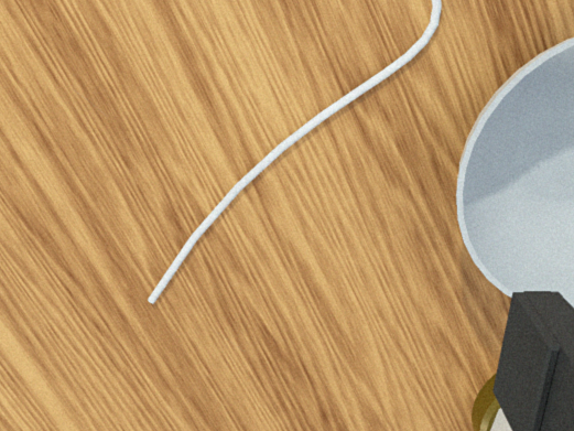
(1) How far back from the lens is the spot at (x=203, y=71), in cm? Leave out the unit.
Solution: 37.2
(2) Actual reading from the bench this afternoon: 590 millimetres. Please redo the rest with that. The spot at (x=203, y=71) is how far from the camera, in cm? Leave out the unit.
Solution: 59
